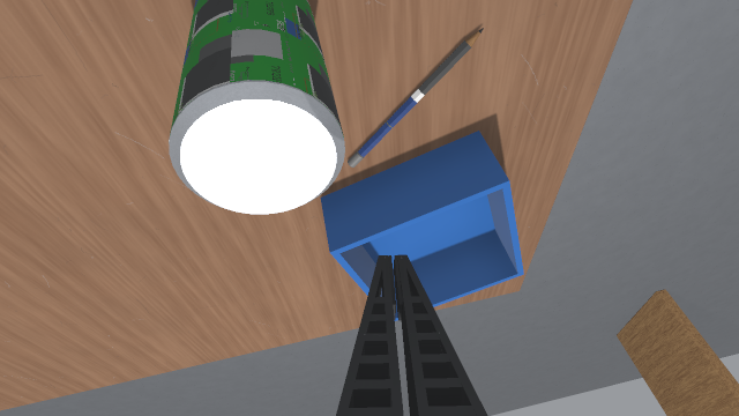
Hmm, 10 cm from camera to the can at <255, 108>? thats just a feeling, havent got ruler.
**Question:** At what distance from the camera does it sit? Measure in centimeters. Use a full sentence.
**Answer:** The distance between the lens and the can at <255, 108> is 13.9 cm.

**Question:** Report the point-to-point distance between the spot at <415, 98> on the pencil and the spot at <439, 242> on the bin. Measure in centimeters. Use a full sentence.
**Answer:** The vector from the spot at <415, 98> on the pencil to the spot at <439, 242> on the bin has a length of 19.1 cm.

